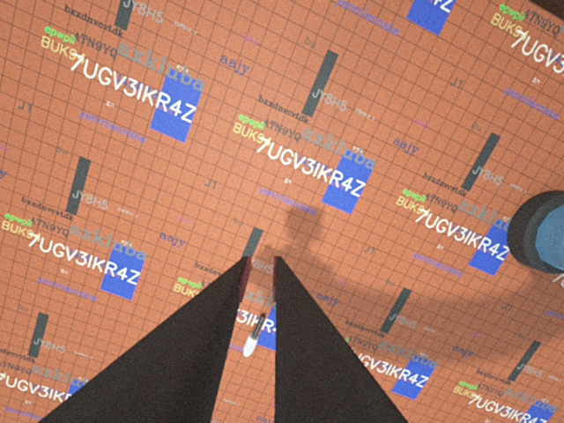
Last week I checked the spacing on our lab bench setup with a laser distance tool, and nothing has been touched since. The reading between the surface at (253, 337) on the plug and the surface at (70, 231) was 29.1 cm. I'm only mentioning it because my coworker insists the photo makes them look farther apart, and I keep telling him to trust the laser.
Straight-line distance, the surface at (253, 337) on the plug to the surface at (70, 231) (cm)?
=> 29.1 cm
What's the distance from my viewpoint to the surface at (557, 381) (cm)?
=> roughly 35.8 cm
